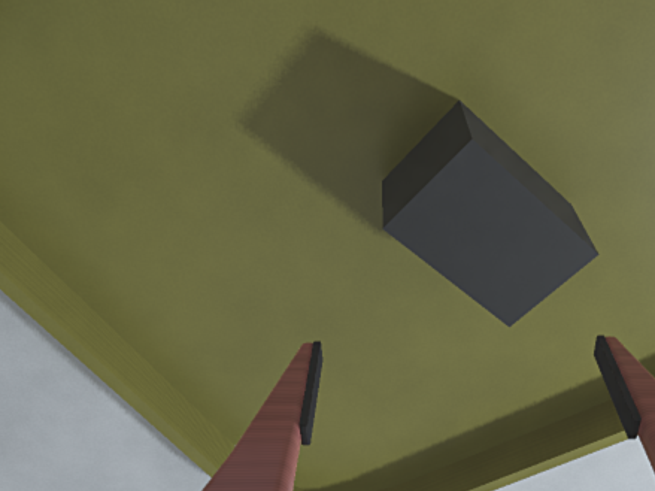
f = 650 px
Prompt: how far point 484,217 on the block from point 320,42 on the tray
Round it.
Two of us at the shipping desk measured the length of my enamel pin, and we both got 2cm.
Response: approx. 7cm

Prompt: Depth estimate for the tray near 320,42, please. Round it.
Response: approx. 19cm

